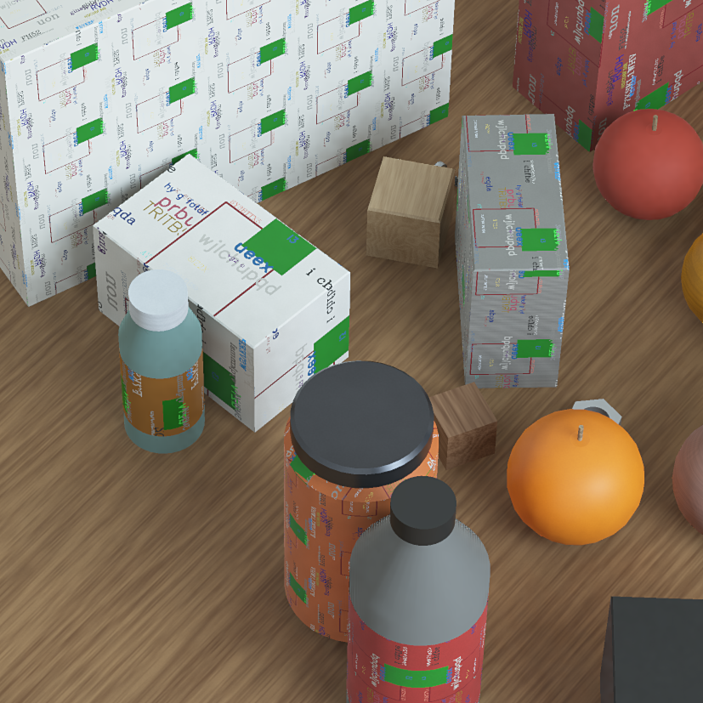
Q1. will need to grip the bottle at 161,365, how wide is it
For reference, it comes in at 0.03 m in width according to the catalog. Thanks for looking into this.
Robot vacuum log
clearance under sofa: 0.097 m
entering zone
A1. 0.03 m.

